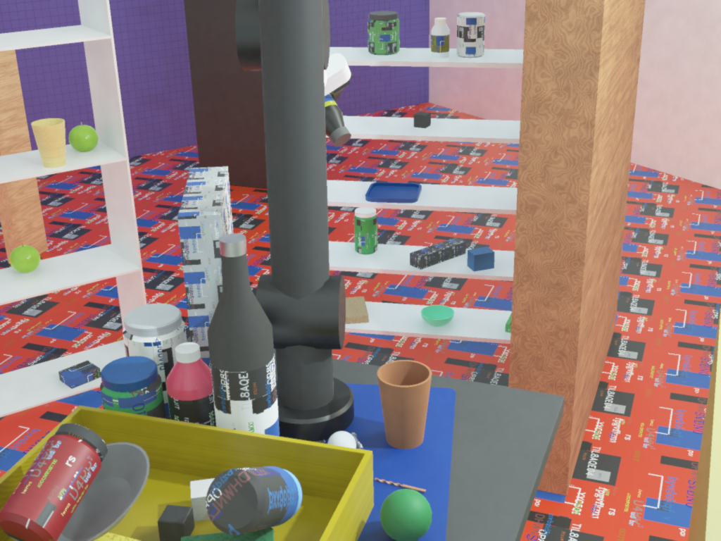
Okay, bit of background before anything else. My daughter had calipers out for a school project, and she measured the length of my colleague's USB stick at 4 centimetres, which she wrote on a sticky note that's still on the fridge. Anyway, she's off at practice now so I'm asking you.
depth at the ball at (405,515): 101 centimetres
